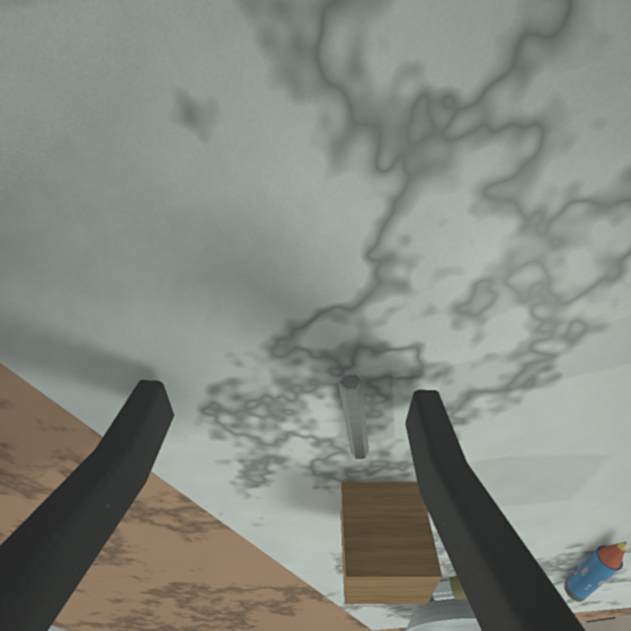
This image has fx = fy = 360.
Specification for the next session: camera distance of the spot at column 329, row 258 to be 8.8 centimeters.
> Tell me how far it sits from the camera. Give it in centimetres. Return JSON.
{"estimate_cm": 10.2}
